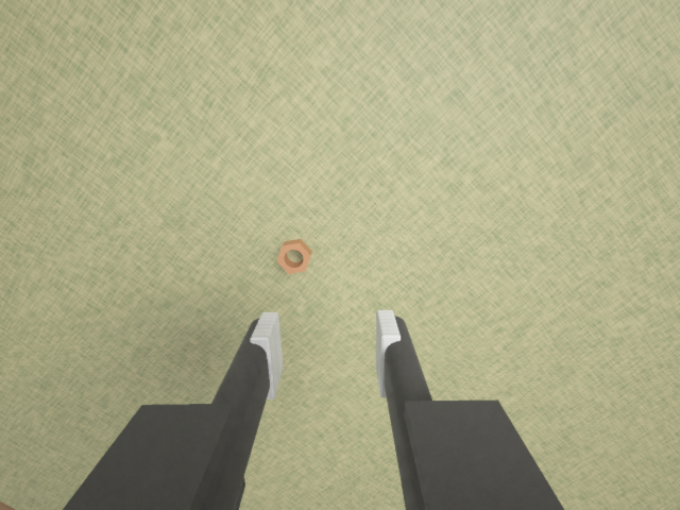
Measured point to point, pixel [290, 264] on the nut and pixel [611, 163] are 10.8 inches apart.
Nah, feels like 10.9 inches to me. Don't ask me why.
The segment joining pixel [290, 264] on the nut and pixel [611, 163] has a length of 10.8 inches.
